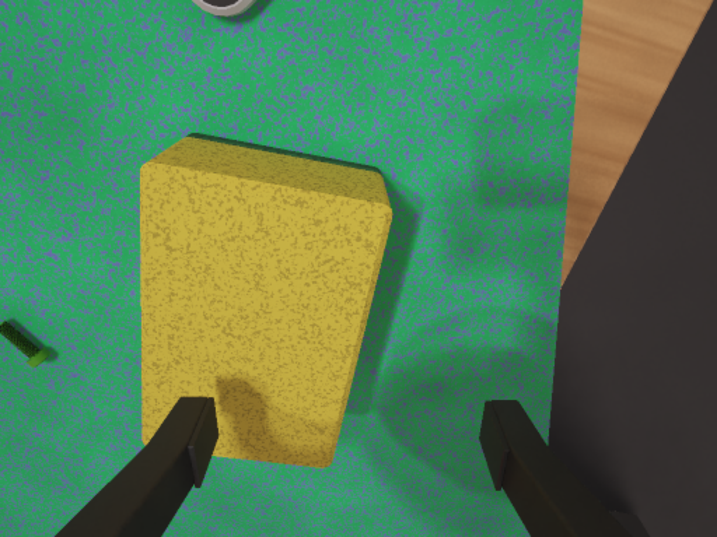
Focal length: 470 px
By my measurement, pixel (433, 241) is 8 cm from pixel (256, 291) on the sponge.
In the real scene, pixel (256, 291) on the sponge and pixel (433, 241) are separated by 8 cm, point to point.
